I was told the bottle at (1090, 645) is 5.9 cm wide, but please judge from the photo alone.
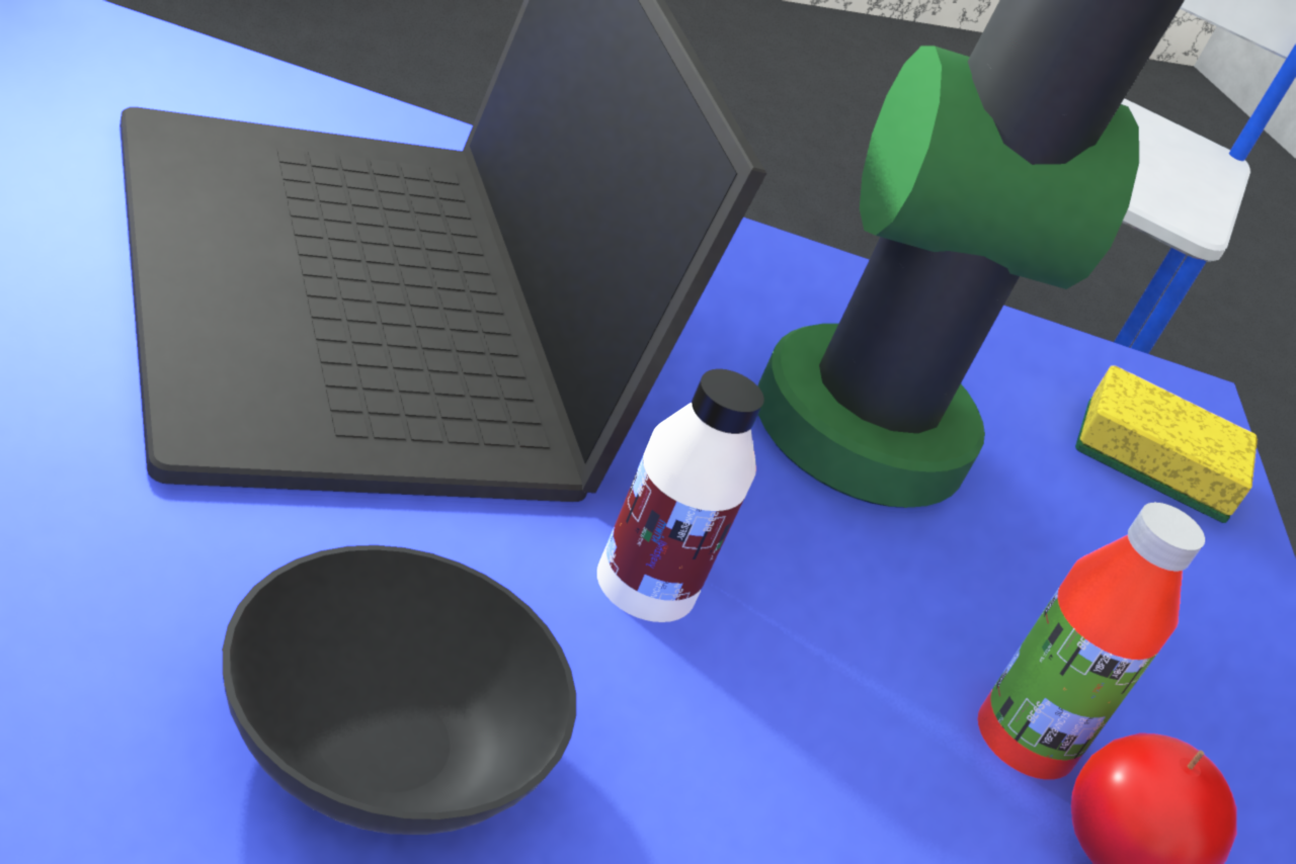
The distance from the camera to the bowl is 68.7 cm.
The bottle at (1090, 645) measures 5.1 cm across.
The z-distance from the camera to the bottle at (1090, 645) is 72.7 cm.
